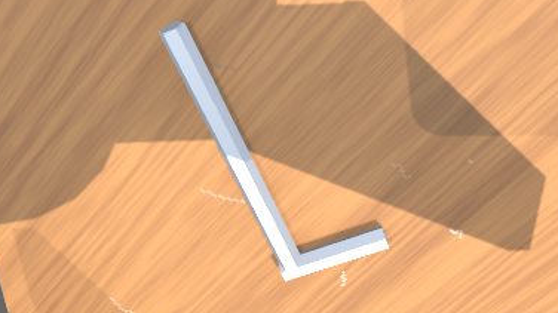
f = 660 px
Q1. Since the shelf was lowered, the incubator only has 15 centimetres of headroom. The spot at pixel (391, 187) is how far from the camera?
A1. Roughly 11.8 centimetres.

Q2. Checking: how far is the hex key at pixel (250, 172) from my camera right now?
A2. Looks like 11.1 centimetres.

